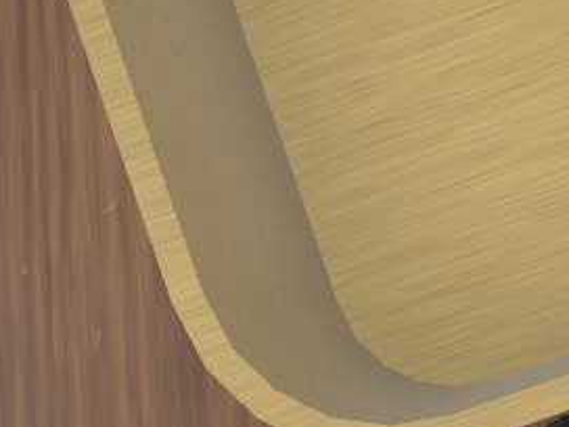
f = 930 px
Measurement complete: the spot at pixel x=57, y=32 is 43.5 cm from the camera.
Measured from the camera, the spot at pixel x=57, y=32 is 43.5 cm away.
